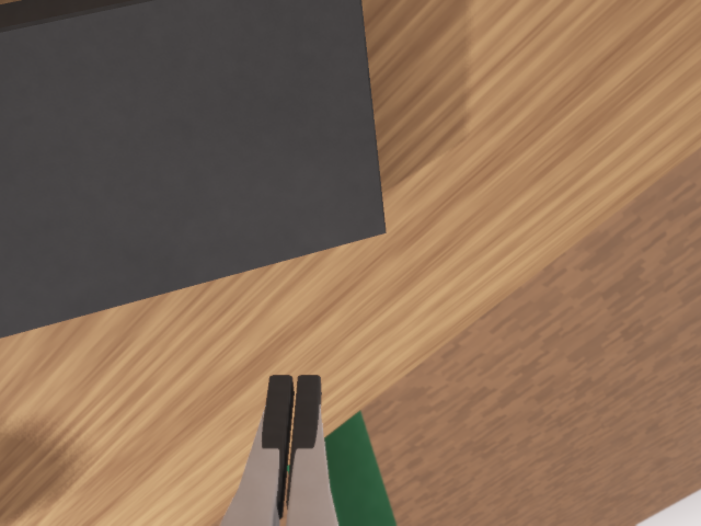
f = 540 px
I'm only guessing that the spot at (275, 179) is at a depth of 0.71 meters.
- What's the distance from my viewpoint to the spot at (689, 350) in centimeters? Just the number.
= 224.3
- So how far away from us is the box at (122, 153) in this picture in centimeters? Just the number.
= 16.2
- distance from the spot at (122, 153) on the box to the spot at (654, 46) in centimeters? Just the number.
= 20.1
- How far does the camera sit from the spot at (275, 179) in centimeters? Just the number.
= 18.1
